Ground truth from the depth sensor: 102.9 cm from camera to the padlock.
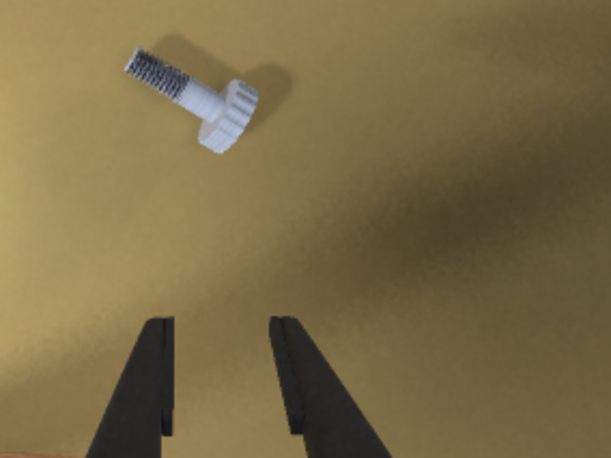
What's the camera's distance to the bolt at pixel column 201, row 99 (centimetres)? 30.4 cm
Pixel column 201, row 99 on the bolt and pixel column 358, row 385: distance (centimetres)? 26.2 cm
